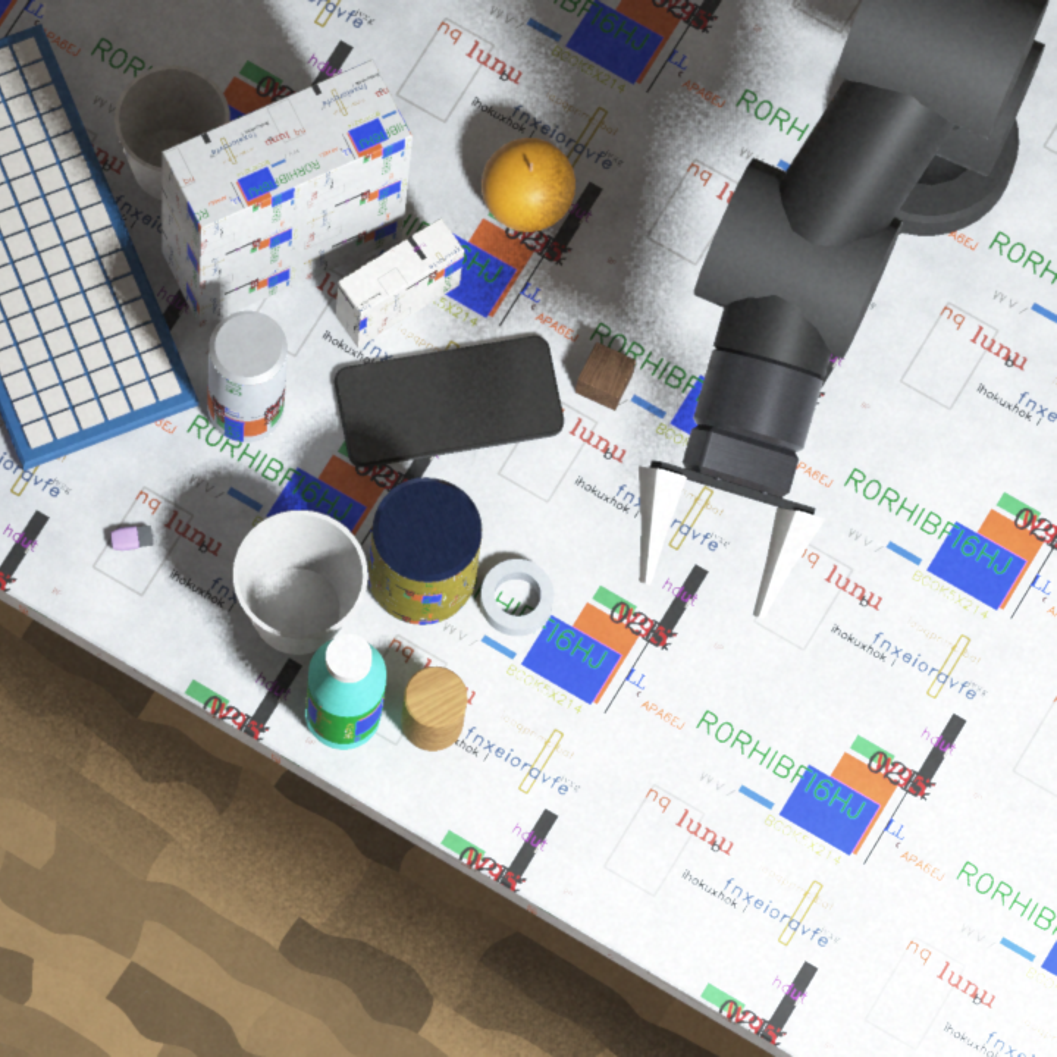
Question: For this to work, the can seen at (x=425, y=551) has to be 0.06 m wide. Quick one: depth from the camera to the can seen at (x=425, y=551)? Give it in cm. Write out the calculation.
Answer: Physical size ≈ 7.3 cm
Edges: (370, 544), (478, 557)
Size in pixels = √((478 - 370)² + (557 - 544)²) = 109 px
Focal length ≈ 6640 px
Distance = focal length × physical size / size in pixels = 6640 × 7.3 / 109 = 444.7 cm
